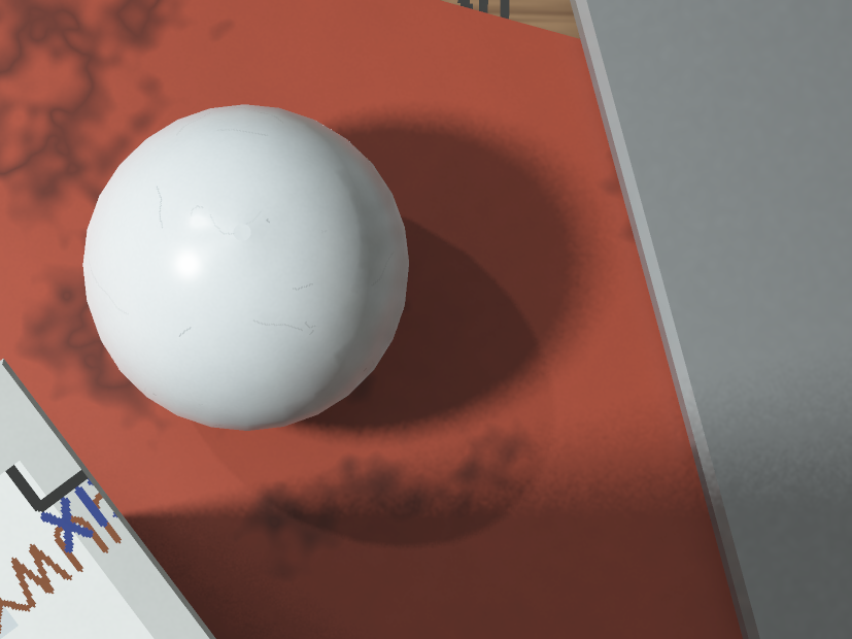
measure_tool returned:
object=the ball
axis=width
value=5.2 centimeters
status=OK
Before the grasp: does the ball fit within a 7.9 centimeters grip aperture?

Yep.

